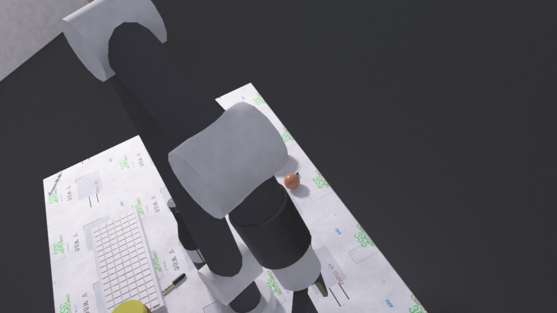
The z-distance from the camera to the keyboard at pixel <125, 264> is 132.7 cm.
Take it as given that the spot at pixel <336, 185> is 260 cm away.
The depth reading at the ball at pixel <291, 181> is 133.5 cm.
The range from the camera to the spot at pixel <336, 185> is 260 cm.
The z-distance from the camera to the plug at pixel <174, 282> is 123.3 cm.
